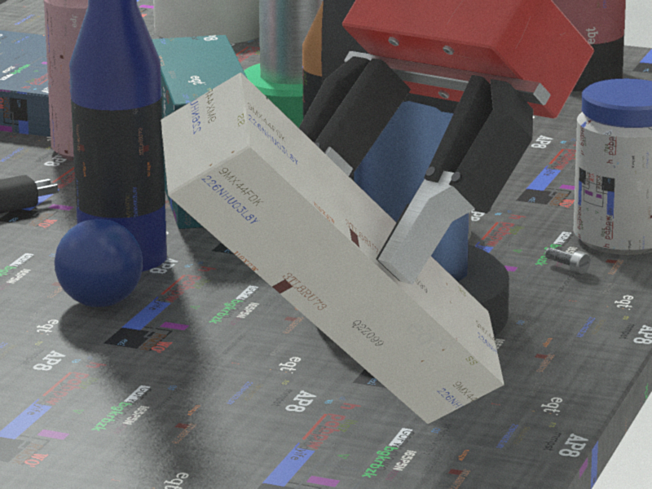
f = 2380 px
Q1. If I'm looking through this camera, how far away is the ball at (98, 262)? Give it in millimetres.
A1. 1500 mm

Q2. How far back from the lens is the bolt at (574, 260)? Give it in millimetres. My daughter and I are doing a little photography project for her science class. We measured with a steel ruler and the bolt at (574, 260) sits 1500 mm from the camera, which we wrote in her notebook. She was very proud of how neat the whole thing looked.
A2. 1500 mm

